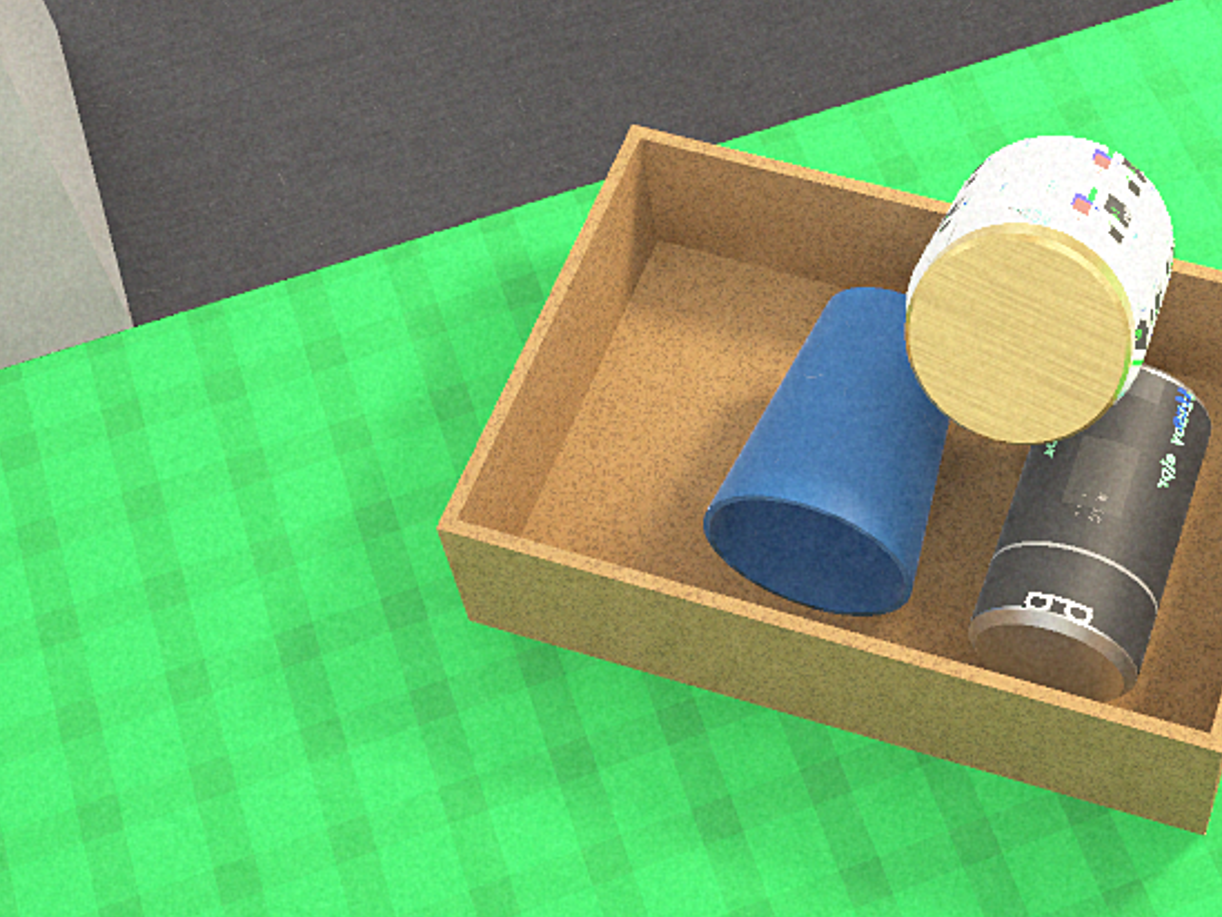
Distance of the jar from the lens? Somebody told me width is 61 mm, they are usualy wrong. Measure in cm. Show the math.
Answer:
Real size ≈ 8.5 cm
Edge pixels: (925, 252), (1151, 327)
Apparent size = √((1151 − 925)² + (327 − 252)²) = 238 px
Focal length ≈ 2500 px
Depth = focal length × real size ÷ apparent size = 2500 × 8.5 ÷ 238 = 89.3 cm
